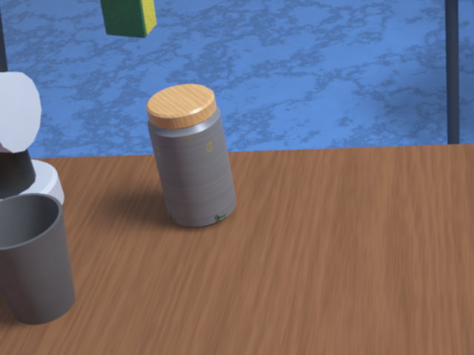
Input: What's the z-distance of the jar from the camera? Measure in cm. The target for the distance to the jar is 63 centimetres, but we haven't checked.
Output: It's 75.6 centimeters away.
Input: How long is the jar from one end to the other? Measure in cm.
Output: I'd say 13.5 centimeters.
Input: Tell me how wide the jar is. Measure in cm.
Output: Somewhere near 6.6 centimeters.
